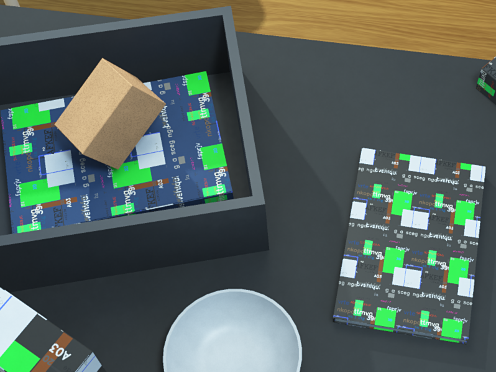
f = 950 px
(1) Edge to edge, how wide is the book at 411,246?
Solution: about 0.147 metres
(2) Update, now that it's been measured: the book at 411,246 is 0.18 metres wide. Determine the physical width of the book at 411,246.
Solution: 0.18 metres
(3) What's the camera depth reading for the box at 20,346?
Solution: about 1.011 metres
